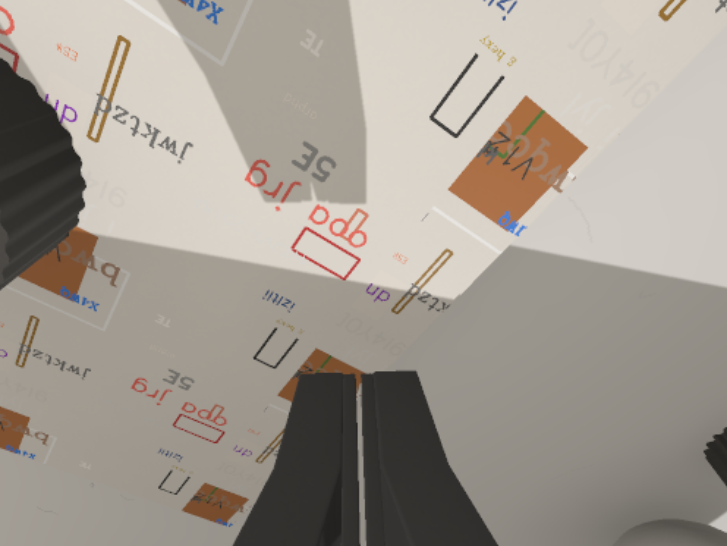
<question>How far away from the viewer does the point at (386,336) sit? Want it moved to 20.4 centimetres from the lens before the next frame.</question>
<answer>11.4 centimetres</answer>
